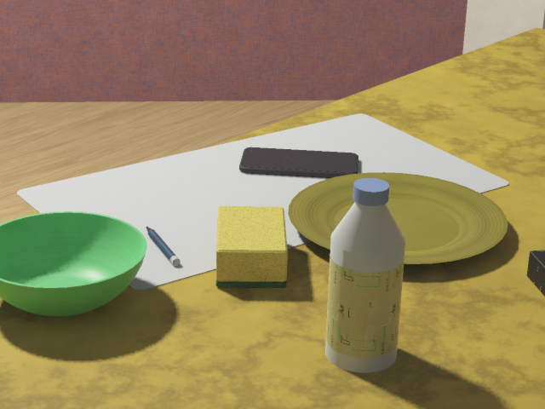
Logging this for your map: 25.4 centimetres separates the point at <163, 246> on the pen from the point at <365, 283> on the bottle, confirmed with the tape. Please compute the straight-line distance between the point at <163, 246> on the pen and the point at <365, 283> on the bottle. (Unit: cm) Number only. 25.4
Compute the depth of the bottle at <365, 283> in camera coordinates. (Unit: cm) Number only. 88.3
